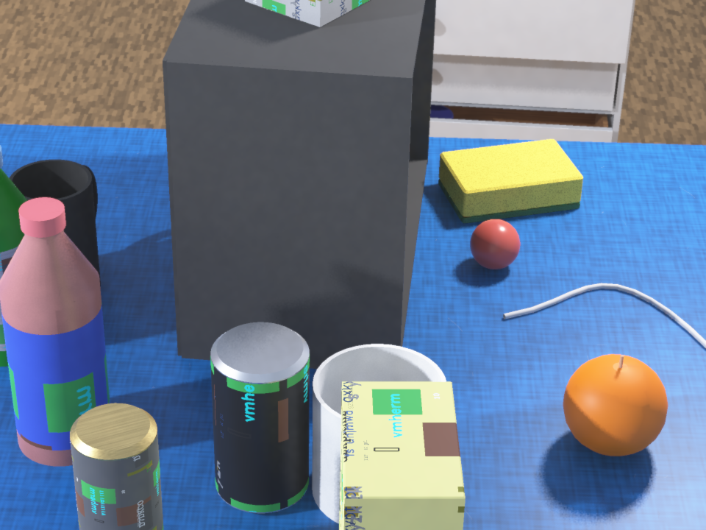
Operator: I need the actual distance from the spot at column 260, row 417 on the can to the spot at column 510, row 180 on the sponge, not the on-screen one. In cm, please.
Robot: Around 45.6 cm, point to point.
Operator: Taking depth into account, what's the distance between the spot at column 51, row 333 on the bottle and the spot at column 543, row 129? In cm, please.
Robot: Looks like 173 cm.
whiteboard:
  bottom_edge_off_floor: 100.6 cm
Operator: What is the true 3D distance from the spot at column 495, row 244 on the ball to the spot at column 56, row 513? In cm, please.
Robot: Approximately 44.3 cm.
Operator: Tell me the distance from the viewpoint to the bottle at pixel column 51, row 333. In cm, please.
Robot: Estimated at 107.7 cm.
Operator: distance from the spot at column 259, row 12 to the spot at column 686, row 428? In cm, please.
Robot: Around 44.4 cm.
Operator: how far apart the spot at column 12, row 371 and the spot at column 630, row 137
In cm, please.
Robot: Roughly 257.8 cm in a straight line.
